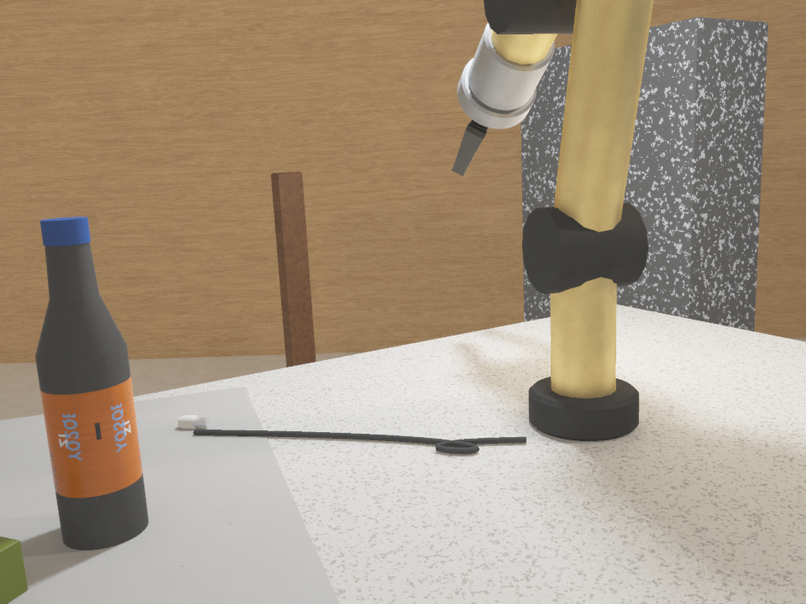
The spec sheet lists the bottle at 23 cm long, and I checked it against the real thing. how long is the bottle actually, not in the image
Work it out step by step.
Physical size = 23.0 cm (from the question)
No estimate is needed, so the answer is 23.0 cm.
